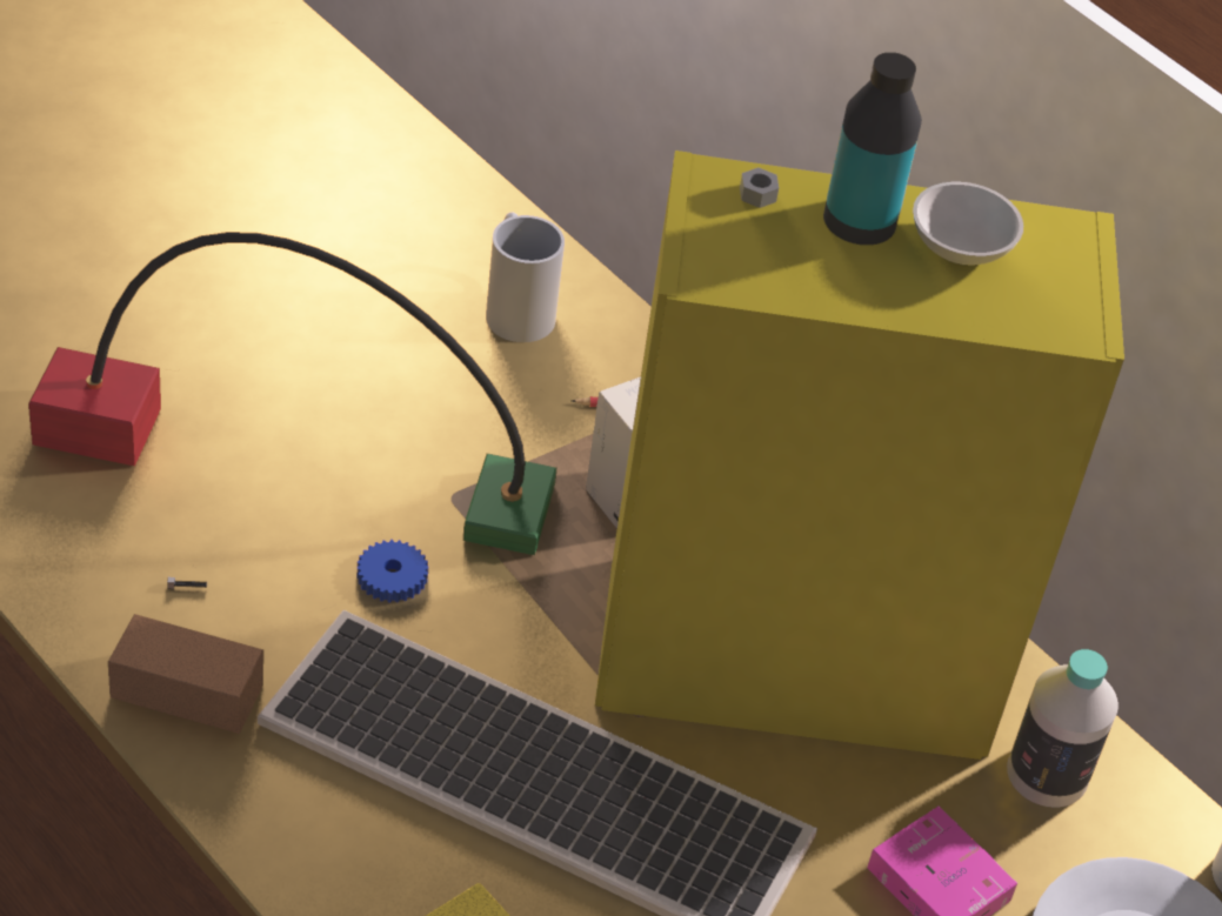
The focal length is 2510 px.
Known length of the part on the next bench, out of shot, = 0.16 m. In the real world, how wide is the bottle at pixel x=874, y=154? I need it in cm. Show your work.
Distance from the camera: about 175.5 cm
Opposite edges: (839, 140), (913, 156)
Size in pixels = sqrt((913 - 839)^2 + (156 - 140)^2) = 76 px
Physical size = distance from the camera * size in pixels / focal length = 175.5 * 76 / 2510 = 5.3 cm
